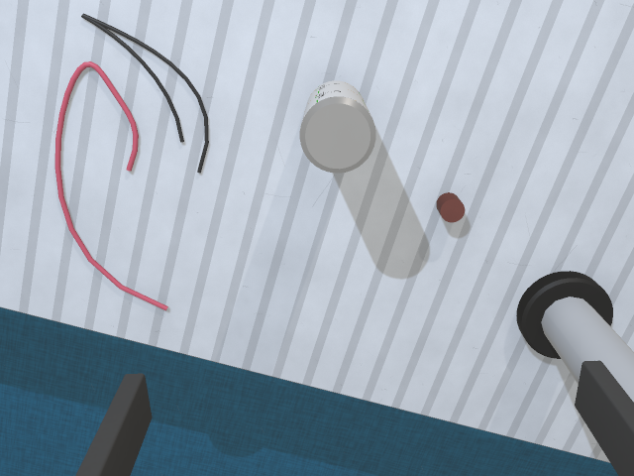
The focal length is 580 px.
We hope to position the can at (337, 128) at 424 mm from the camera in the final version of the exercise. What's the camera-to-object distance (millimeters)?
About 398 mm
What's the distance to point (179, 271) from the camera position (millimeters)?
About 583 mm
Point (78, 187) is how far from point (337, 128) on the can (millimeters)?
About 288 mm
